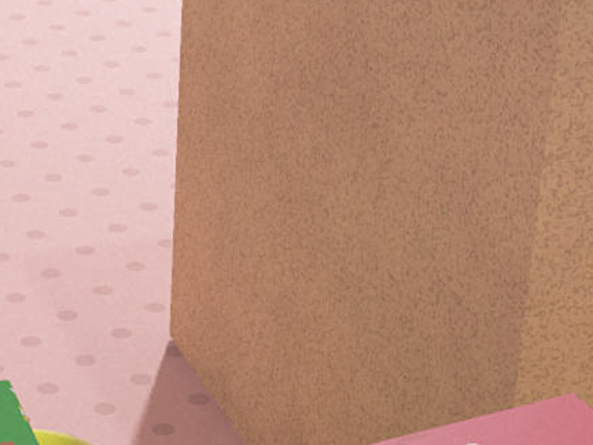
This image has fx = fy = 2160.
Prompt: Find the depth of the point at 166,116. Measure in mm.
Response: 791 millimetres.

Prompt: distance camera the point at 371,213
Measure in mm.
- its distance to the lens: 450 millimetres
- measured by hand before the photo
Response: 450 millimetres.

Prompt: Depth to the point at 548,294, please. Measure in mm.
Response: 392 millimetres.

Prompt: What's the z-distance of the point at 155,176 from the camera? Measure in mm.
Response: 678 millimetres.

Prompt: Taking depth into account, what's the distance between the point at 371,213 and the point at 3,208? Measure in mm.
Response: 227 millimetres.

